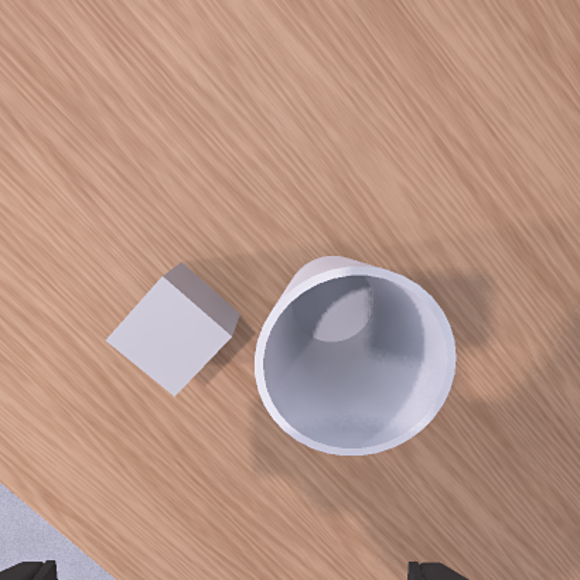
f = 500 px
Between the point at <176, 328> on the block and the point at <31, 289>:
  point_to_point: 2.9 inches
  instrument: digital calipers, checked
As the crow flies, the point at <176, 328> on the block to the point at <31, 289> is 2.9 inches.
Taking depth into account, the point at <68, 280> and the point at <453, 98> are 6.6 inches apart.
